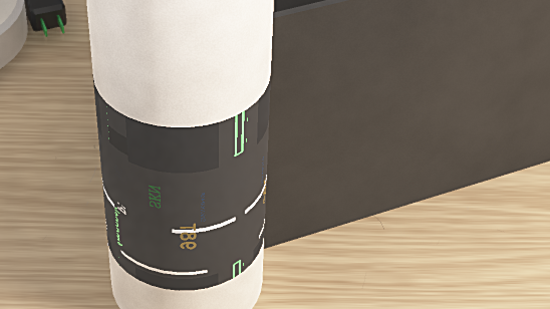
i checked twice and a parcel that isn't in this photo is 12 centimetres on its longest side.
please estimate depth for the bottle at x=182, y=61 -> Approx. 49.7 centimetres.
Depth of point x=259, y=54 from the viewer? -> Approx. 52.2 centimetres.
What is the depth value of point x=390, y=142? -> Approx. 66.6 centimetres.
